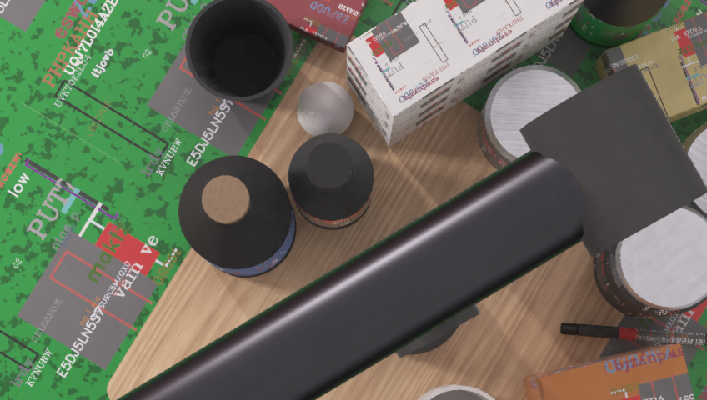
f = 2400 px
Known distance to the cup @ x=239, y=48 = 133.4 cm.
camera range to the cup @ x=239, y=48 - 133.4 cm
